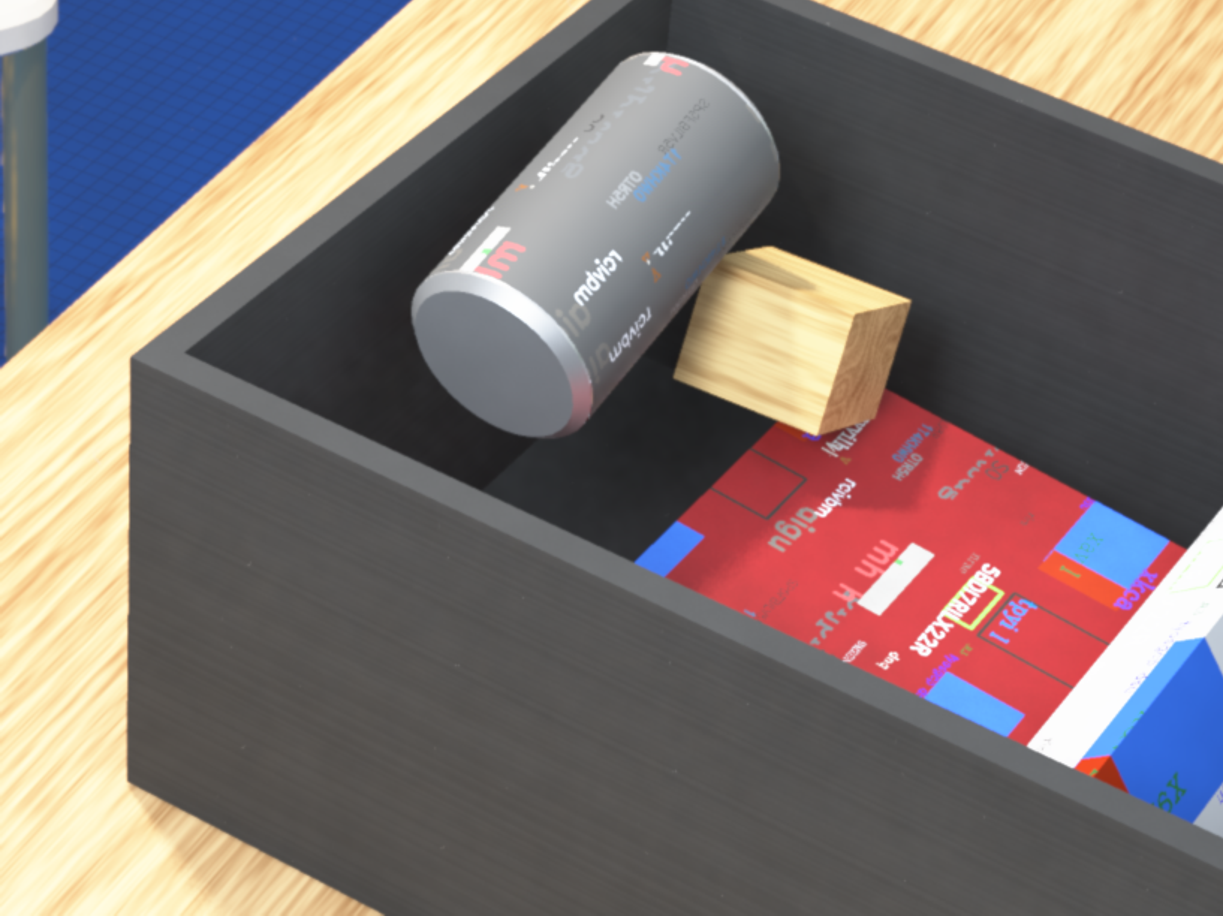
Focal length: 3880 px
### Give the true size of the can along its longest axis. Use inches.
roughly 5.2 inches

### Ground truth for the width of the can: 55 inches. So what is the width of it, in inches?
That 55 inches doesn't fit this picture. I'd estimate 2.6 inches.

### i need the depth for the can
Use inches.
roughly 46.7 inches

